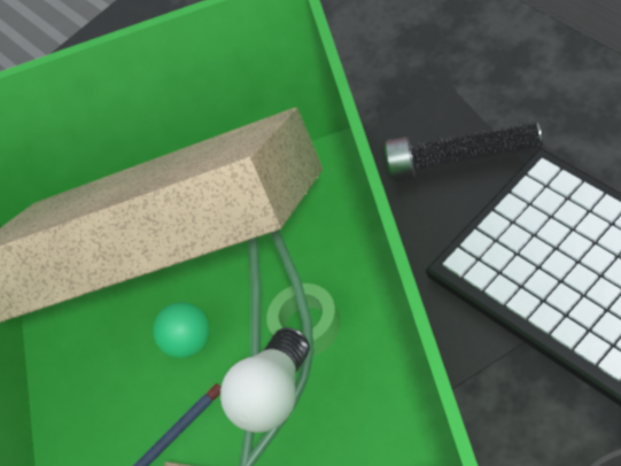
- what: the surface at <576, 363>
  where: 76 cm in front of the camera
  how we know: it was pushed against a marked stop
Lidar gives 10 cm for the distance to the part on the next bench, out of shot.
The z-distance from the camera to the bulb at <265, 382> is 69.6 cm.
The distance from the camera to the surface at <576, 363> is 76 cm.
